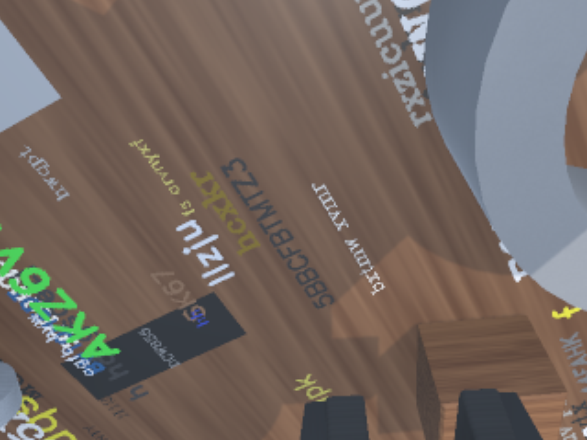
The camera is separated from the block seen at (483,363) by 181 millimeters.
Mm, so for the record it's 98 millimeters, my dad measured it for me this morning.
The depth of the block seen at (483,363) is 98 millimeters.
